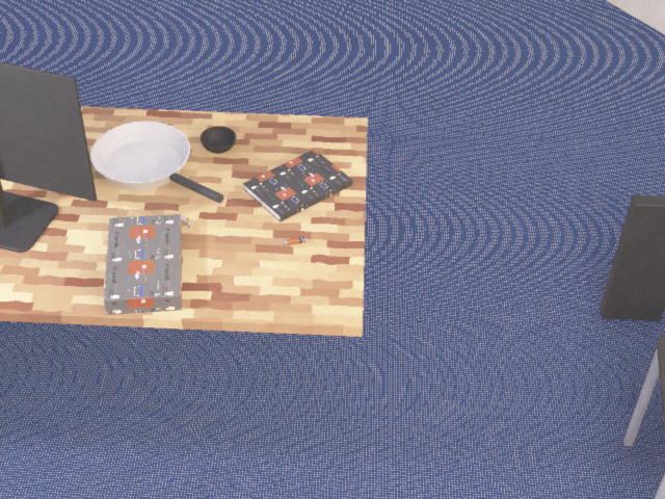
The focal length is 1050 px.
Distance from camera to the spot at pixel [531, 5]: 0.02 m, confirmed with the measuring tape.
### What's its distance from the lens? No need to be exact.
Roughly 4.8 m. The 0.02 m figure must have the wrong number or unit.

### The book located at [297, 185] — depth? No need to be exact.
About 2.5 m.

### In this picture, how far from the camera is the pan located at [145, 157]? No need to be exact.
About 2.6 m.

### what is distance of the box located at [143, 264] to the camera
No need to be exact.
About 2.3 m.

